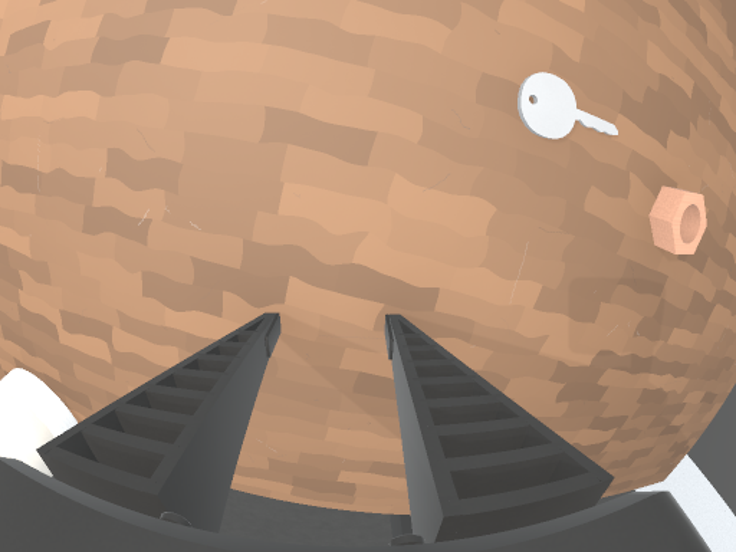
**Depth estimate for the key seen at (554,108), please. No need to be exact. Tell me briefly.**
The camera sees the key seen at (554,108) at a depth of 4 inches.

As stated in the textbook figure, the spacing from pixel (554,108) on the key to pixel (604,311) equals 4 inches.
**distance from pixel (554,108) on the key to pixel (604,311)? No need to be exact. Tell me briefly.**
A string stretched from pixel (554,108) on the key to pixel (604,311) would measure 4 inches.

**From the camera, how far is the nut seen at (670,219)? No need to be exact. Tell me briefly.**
Relative to the camera, the nut seen at (670,219) sits at a depth of 4 inches.

